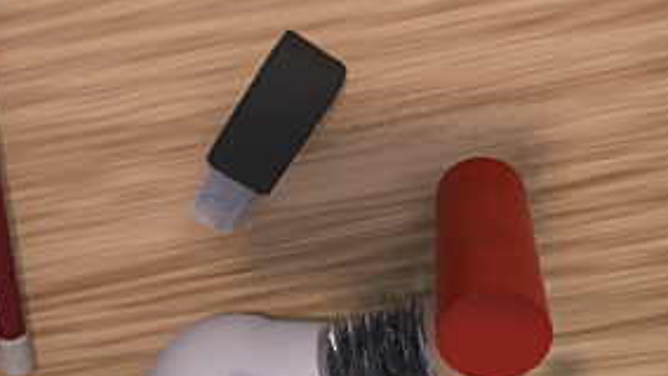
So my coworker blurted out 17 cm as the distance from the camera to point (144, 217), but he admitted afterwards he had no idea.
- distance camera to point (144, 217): 20.4 cm
